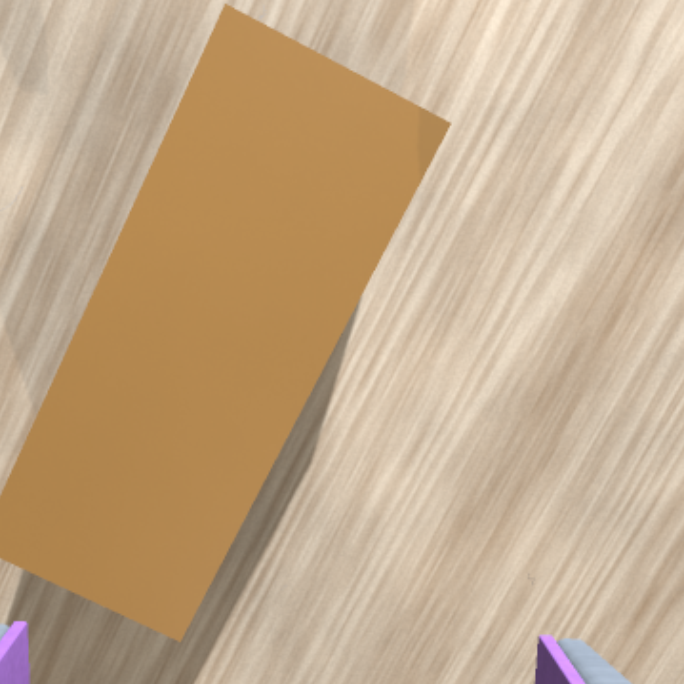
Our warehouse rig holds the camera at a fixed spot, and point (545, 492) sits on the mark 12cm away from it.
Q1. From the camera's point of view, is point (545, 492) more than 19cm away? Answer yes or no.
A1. No.

